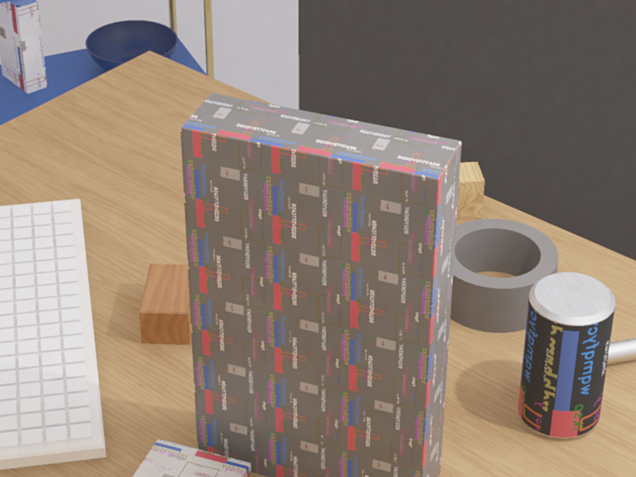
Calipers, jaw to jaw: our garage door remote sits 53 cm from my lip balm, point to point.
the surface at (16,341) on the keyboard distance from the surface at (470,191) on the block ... 45.1 cm
